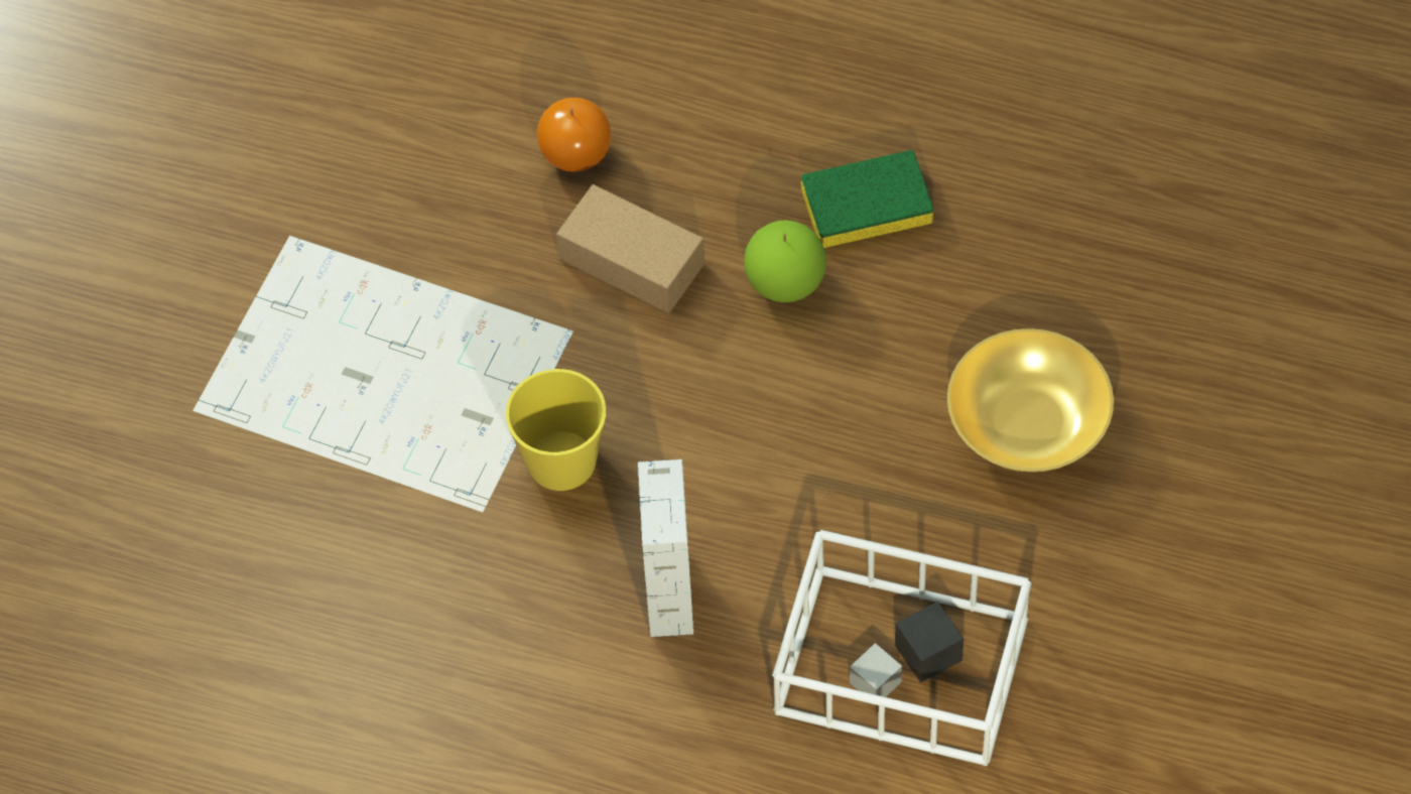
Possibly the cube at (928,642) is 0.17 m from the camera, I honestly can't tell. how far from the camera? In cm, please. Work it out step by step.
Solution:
True size ≈ 5.4 cm
Endpoints: (902, 656), (955, 627)
Size in the image = √((955 - 902)² + (656 - 627)²) = 60 px
Focal length ≈ 3830 px
Distance = focal length · true size / size in the image = 3830 · 5.4 / 60 = 344.7 cm
